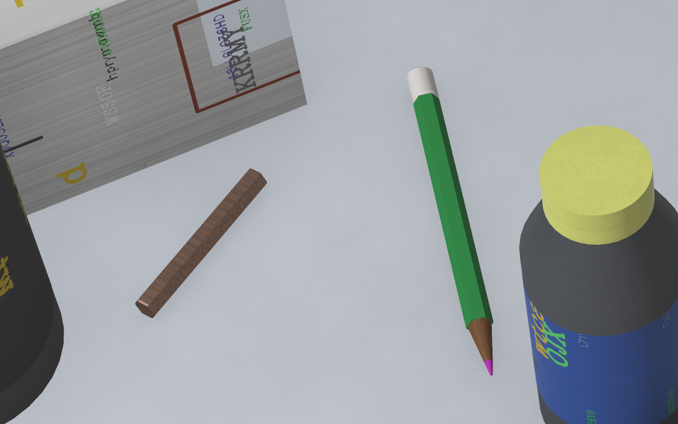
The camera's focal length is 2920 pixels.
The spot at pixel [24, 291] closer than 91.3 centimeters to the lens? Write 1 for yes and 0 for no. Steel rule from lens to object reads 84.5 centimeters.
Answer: 1
